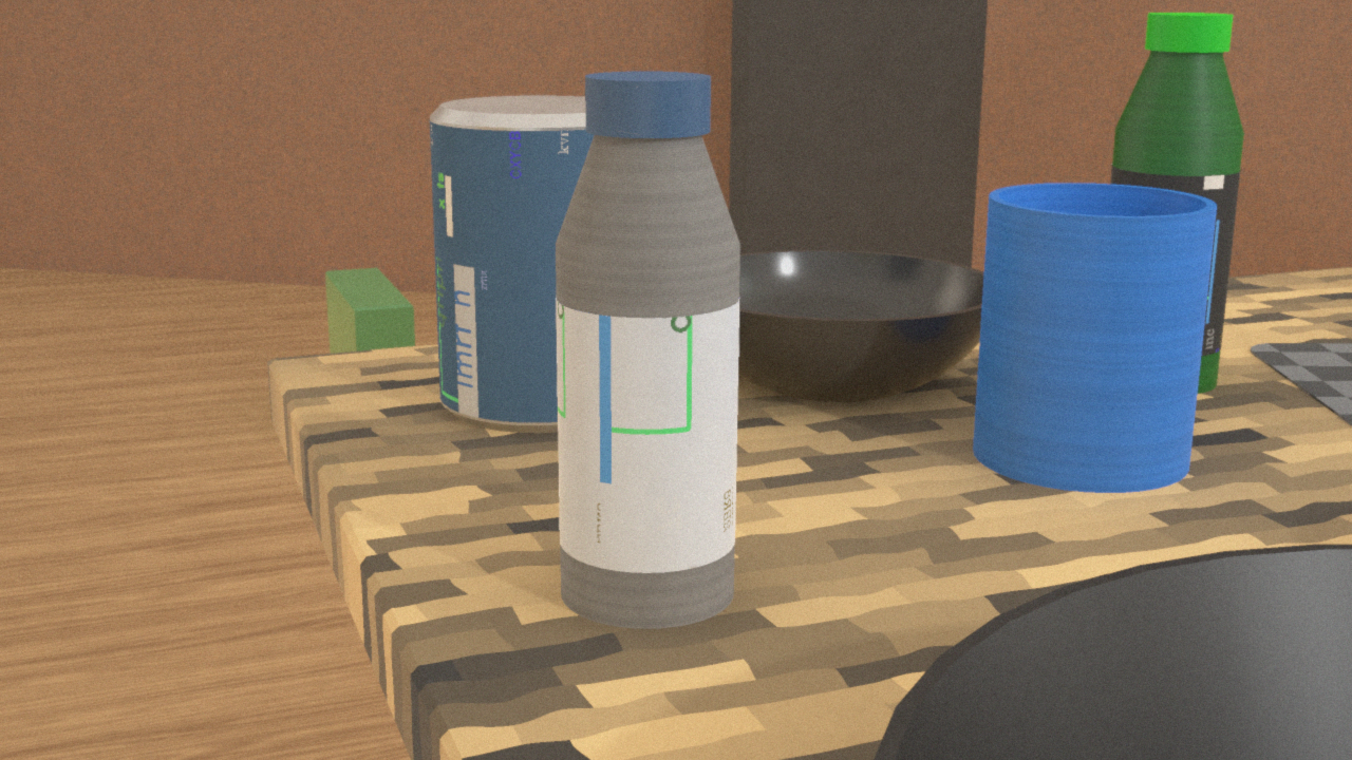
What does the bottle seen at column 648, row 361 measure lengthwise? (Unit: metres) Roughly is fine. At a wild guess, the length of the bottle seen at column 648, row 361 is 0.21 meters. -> 0.14 meters
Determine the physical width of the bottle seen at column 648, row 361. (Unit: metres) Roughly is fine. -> 0.04 meters
